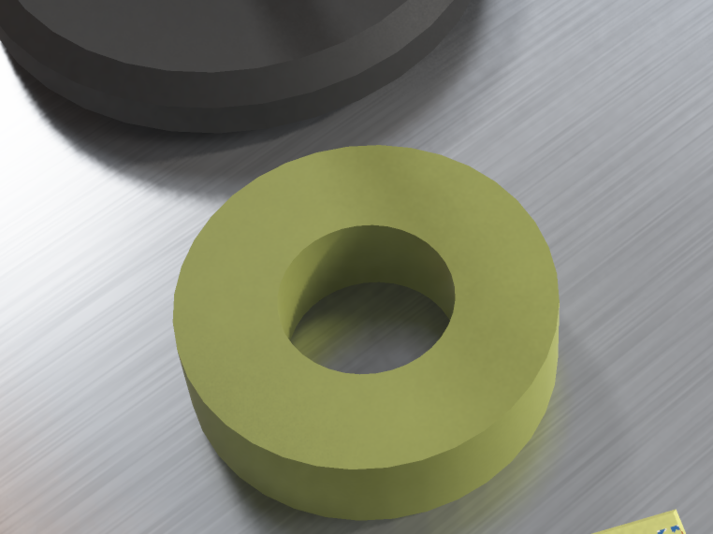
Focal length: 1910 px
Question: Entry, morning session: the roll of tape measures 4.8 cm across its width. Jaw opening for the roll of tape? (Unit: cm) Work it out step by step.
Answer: Actual span = 4.8 cm (as stated)
So the width is 4.8 cm.
